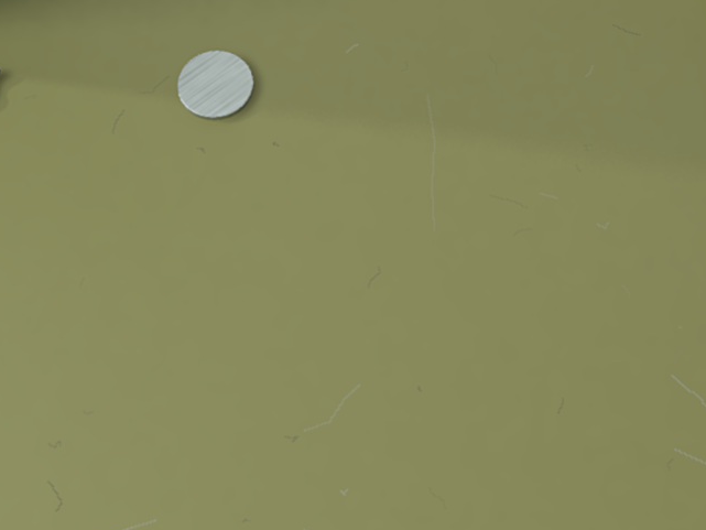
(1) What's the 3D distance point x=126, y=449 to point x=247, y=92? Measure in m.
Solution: 0.093 m
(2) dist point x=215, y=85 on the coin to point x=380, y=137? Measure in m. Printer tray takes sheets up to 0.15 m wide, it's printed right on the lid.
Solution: 0.042 m
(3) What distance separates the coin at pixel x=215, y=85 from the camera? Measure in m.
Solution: 0.569 m
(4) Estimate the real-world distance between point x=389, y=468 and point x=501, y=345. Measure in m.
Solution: 0.039 m
